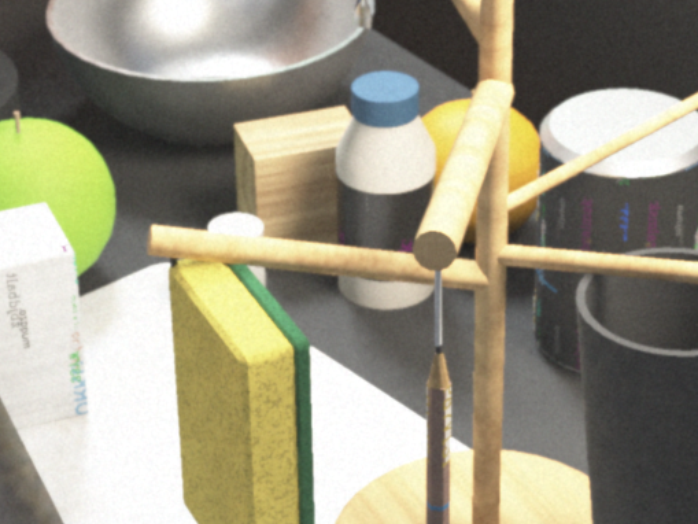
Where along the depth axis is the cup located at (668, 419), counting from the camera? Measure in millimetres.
818
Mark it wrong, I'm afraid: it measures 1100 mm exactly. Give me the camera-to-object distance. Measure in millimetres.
1100
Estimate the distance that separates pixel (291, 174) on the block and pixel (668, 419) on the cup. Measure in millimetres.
466
